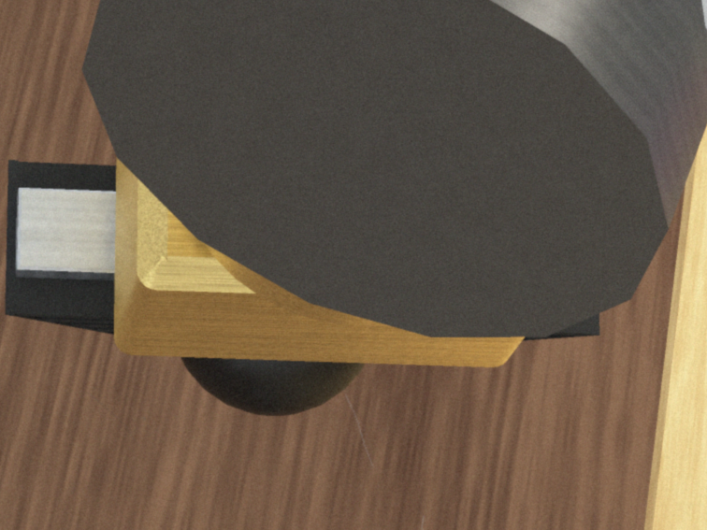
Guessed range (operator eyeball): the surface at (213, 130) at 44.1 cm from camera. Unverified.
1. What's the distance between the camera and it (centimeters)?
49.8 cm
